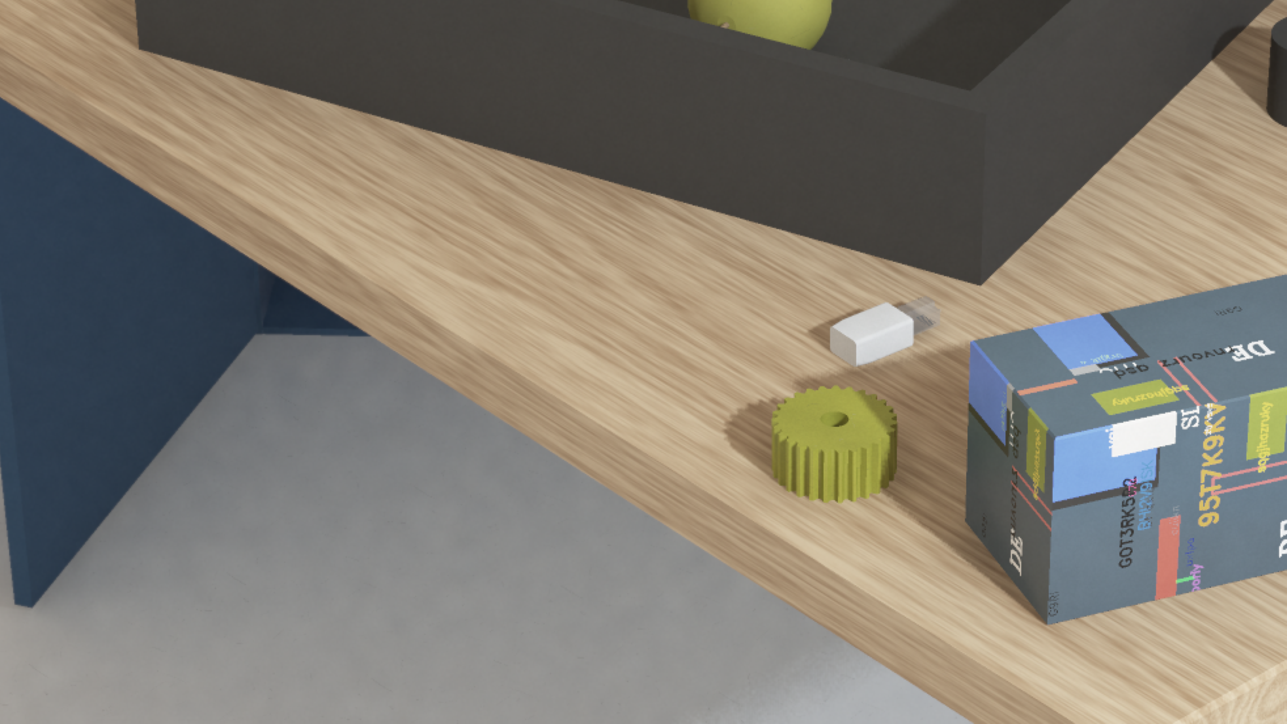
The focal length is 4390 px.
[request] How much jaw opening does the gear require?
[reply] 0.04 m
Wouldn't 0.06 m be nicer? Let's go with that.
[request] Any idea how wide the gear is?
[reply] 0.04 m
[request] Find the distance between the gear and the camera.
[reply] 1.55 m
